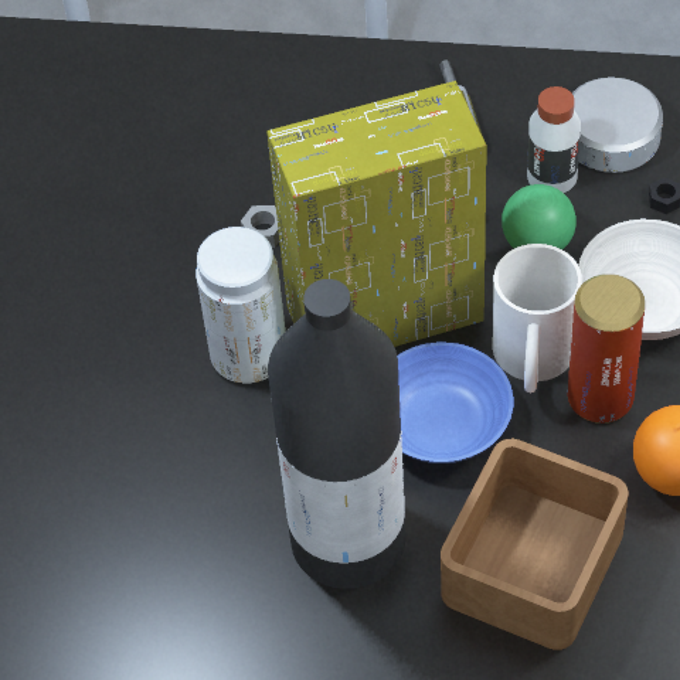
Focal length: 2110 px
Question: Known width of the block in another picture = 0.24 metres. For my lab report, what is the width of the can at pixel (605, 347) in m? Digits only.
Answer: 0.05

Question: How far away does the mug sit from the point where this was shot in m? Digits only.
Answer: 1.62

